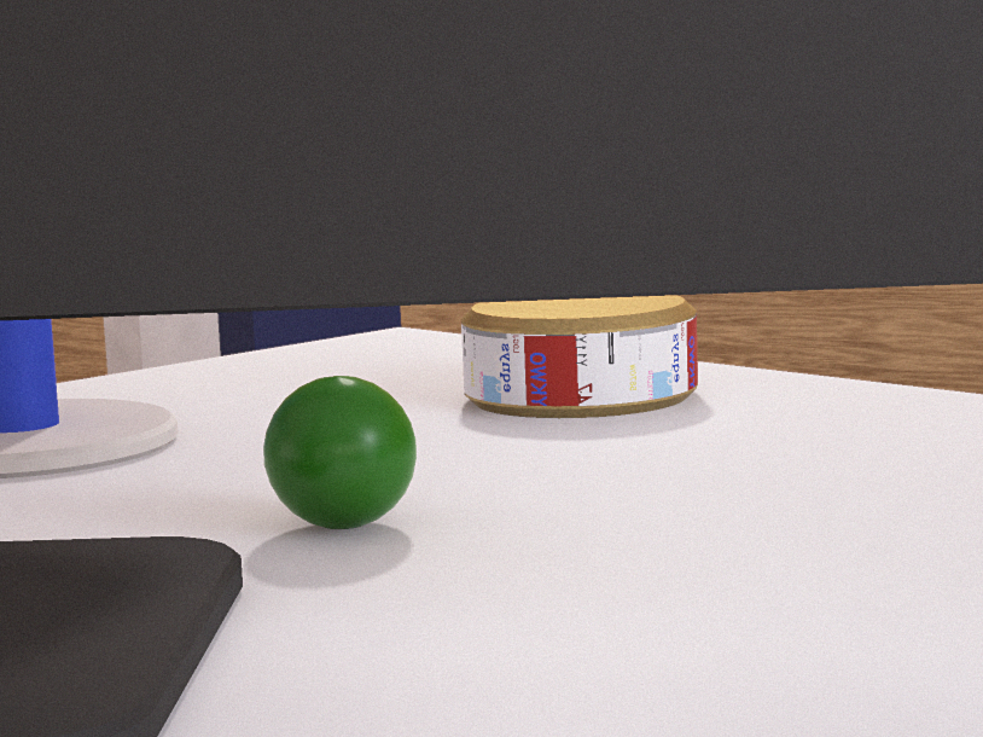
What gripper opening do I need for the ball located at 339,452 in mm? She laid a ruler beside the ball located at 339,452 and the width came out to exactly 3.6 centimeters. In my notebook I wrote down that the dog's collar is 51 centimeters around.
36

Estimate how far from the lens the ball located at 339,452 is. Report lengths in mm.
517

